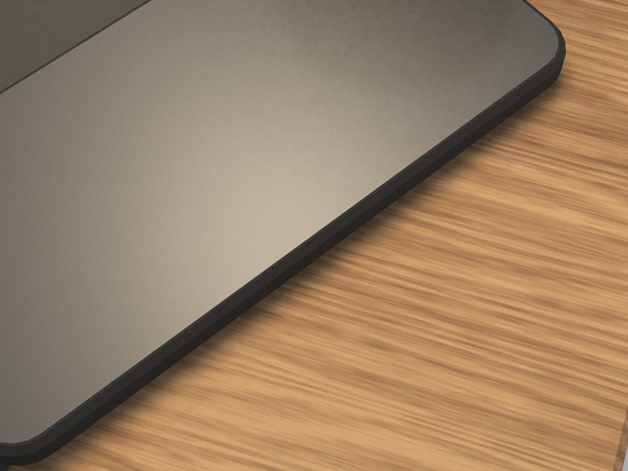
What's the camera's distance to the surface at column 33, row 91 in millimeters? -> Roughly 292 millimetres
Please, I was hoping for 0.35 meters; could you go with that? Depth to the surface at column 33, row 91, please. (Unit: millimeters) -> Roughly 292 millimetres
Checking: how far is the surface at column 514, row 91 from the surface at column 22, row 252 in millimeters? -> Roughly 112 millimetres
